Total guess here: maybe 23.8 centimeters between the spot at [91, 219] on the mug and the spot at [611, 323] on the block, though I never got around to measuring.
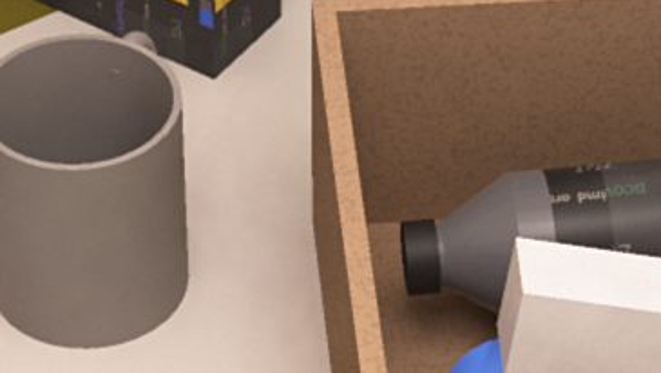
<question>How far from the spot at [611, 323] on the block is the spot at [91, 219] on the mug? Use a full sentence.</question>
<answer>A straight line from the spot at [91, 219] on the mug to the spot at [611, 323] on the block would be 22.7 centimeters long.</answer>
